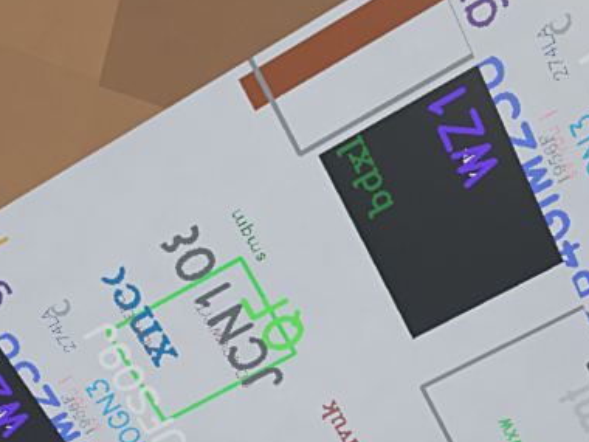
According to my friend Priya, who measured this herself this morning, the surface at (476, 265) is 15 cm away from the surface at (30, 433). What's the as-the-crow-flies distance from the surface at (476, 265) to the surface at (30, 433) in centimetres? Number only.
15

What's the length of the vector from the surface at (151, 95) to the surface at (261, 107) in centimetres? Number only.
3.1

